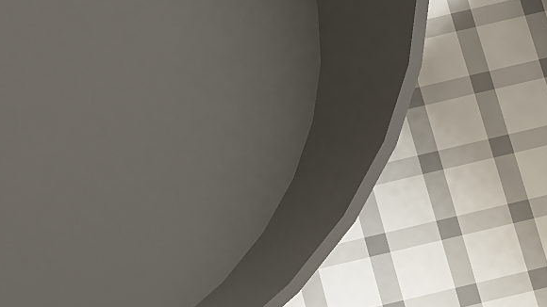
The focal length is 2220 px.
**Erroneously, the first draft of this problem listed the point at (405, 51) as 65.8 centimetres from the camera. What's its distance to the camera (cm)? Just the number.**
51.5

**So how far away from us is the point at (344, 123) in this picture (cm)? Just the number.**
53.1

